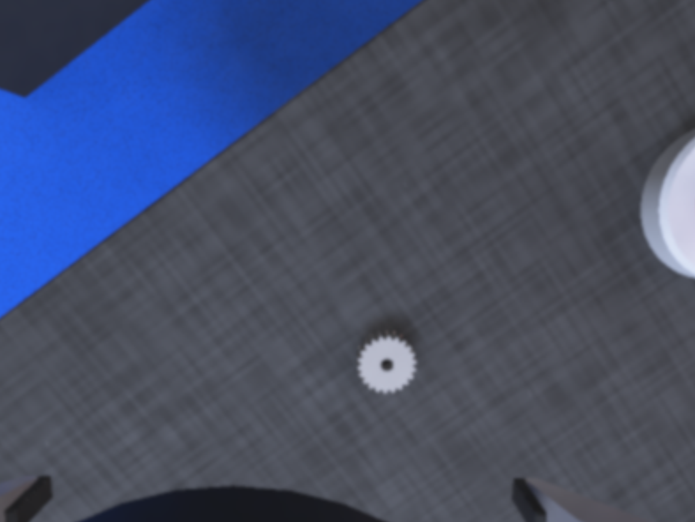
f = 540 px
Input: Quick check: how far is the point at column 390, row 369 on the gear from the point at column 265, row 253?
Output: Estimated: 0.099 meters.
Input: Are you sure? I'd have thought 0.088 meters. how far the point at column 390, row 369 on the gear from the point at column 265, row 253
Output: Close to 0.099 meters.
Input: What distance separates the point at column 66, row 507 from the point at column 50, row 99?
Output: Roughly 0.759 meters in a straight line.
